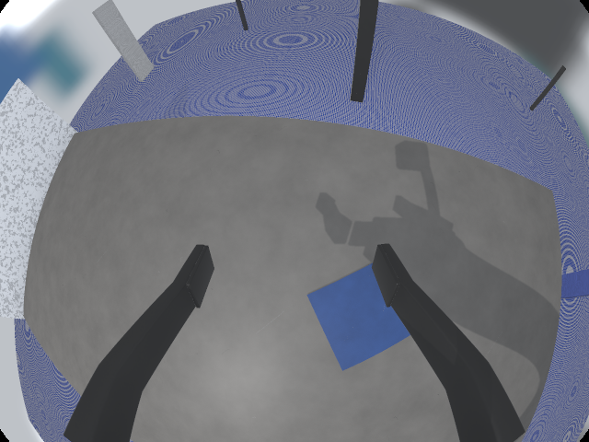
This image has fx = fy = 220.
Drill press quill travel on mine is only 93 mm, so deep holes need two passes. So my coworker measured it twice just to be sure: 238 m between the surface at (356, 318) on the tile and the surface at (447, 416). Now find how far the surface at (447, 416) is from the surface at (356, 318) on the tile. I think there's been a mix-up: it looks like 238 mm, not 238 m.
